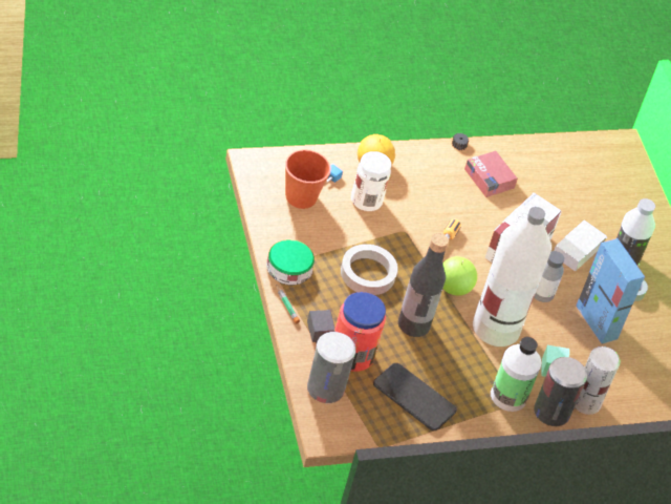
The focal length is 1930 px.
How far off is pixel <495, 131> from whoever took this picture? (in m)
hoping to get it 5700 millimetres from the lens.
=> Around 5.01 metres
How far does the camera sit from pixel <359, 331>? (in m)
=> Around 3.28 metres
